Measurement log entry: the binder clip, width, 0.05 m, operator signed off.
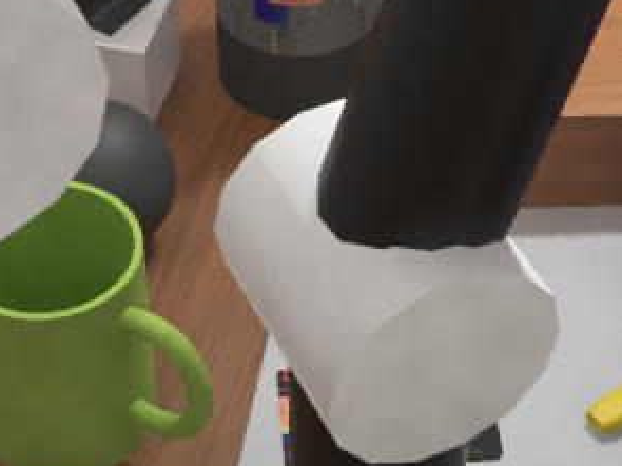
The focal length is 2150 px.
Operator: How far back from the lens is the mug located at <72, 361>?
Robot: 0.789 m.
